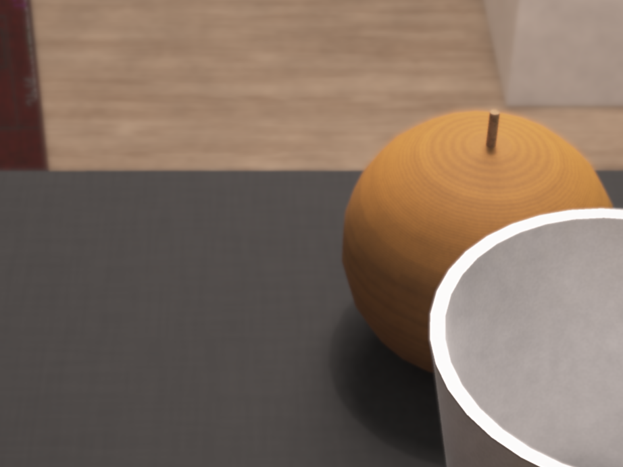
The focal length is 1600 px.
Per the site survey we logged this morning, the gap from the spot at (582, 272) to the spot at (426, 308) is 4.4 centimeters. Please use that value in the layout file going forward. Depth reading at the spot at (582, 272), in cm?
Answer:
37.7
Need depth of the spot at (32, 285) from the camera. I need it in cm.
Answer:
46.5
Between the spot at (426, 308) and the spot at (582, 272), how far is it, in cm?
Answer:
4.4
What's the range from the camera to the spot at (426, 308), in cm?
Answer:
40.2
